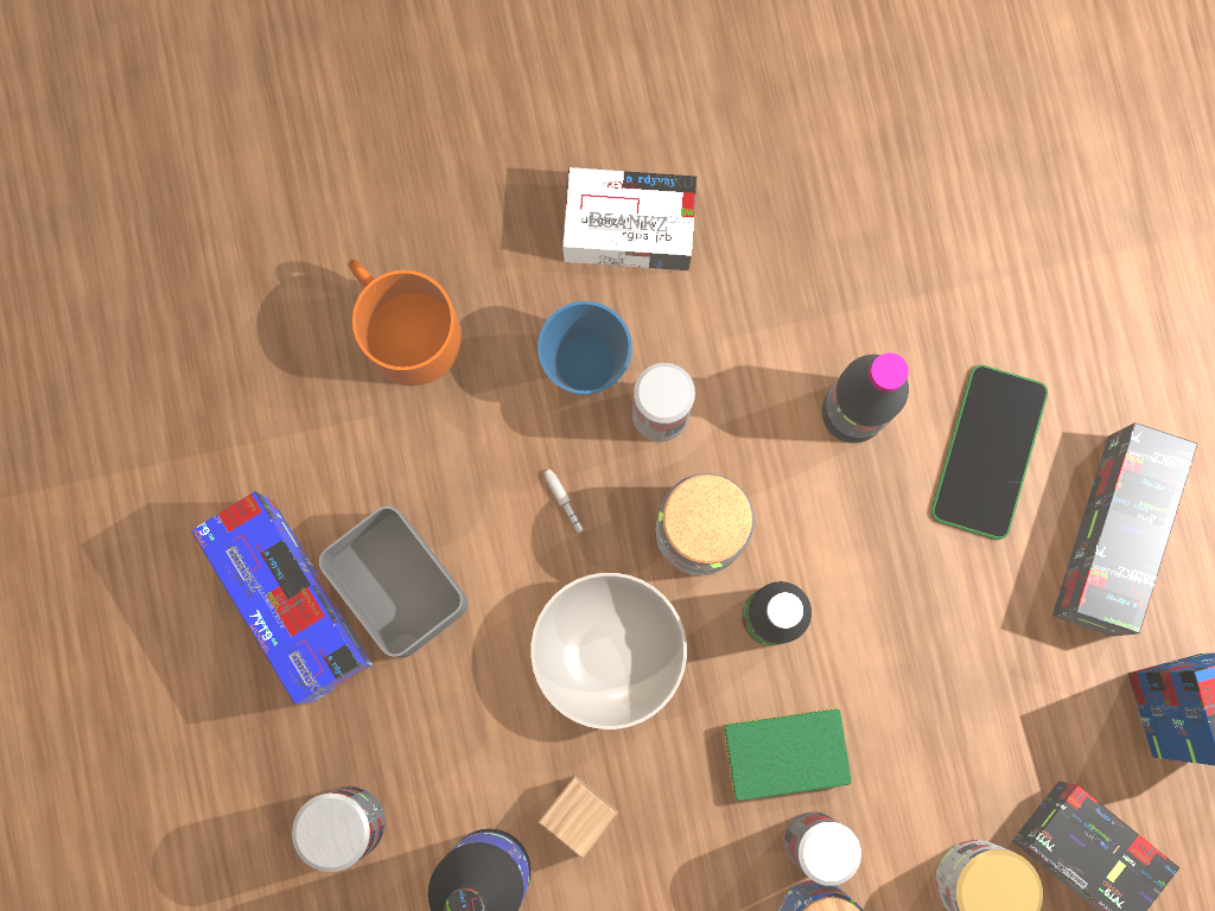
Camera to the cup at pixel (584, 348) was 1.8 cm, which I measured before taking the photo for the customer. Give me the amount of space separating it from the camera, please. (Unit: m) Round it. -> Roughly 1.8 metres. The 1.8 cm figure must have the wrong number or unit.
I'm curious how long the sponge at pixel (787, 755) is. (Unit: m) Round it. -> 0.1 metres
